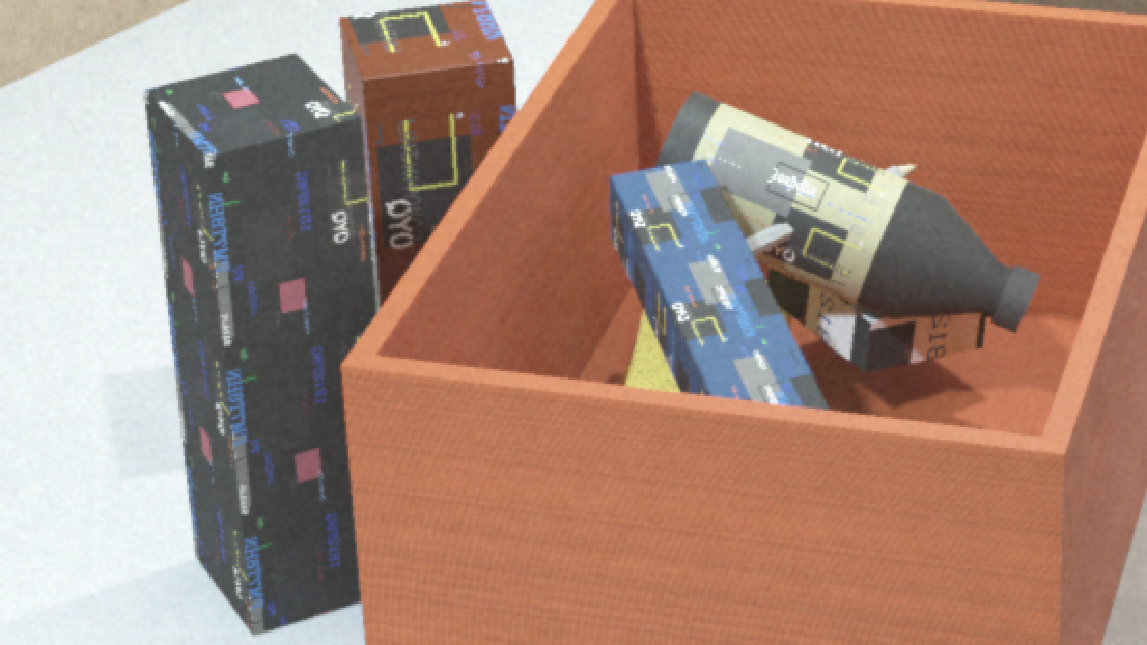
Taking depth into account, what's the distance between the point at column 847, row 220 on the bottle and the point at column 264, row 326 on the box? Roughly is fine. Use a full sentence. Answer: As the crow flies, the point at column 847, row 220 on the bottle to the point at column 264, row 326 on the box is 29 cm.
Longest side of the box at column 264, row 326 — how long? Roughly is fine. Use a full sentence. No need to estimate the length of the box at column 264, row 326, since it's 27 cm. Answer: The overall length of the box at column 264, row 326 works out to 27 cm.
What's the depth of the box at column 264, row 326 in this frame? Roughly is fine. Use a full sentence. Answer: The box at column 264, row 326 has a depth from the camera of 161 cm.
